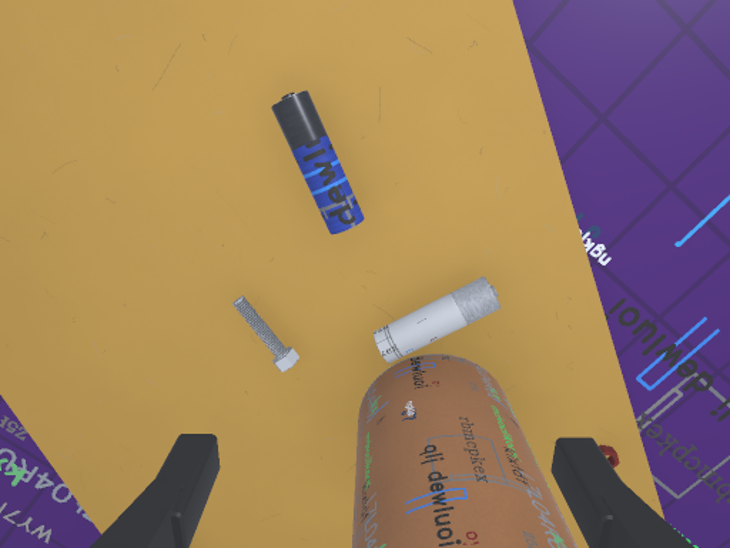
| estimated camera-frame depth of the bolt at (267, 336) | 20.3 centimeters |
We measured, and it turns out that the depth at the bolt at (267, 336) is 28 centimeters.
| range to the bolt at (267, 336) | 28 centimeters |
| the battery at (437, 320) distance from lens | 26.6 centimeters |
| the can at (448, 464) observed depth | 19.6 centimeters |
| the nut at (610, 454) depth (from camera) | 30.4 centimeters |
